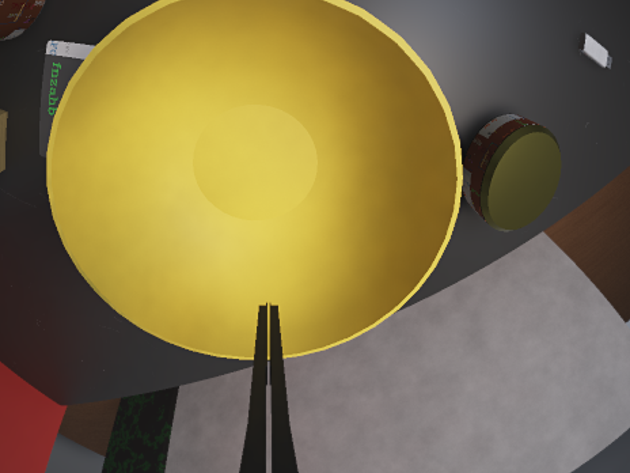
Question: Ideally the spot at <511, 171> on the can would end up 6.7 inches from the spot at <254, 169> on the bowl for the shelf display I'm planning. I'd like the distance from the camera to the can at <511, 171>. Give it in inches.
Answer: 7.2 inches

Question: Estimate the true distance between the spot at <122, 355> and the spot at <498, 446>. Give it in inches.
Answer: 21.9 inches

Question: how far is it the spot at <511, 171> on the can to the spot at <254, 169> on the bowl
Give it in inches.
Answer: 6.8 inches

